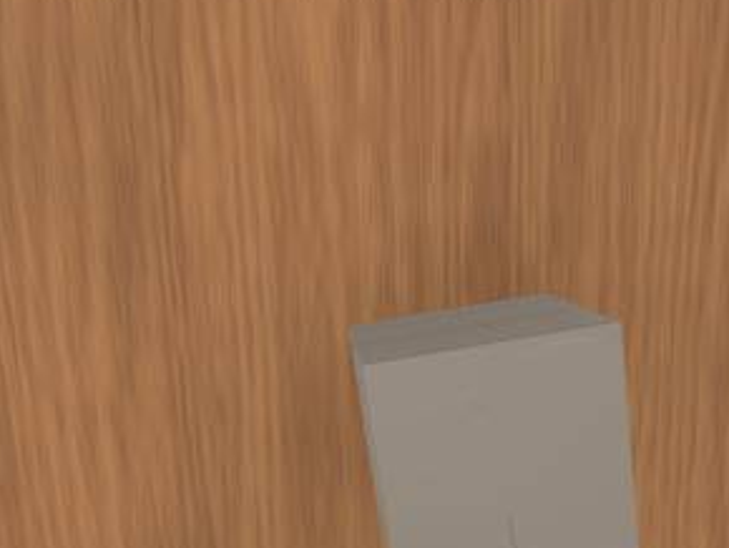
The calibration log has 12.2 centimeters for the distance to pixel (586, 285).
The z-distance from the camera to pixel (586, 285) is 12.2 centimeters.
